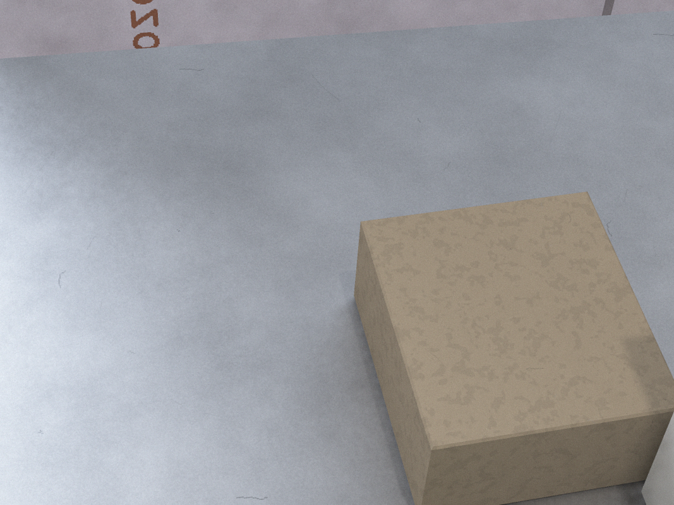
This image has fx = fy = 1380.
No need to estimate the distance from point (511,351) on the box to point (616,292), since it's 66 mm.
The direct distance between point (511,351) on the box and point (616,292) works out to 66 mm.
